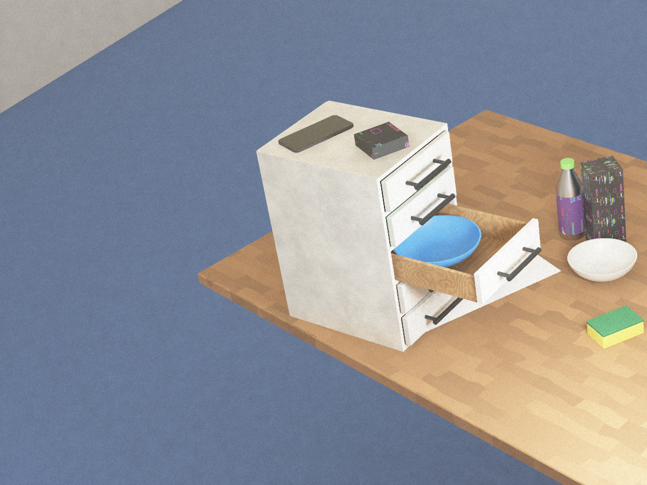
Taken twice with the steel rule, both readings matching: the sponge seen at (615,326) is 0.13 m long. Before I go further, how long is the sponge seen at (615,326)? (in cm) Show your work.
Physical size = 13.0 cm (from the question)
There's nothing to calculate: the length is 13.0 cm.
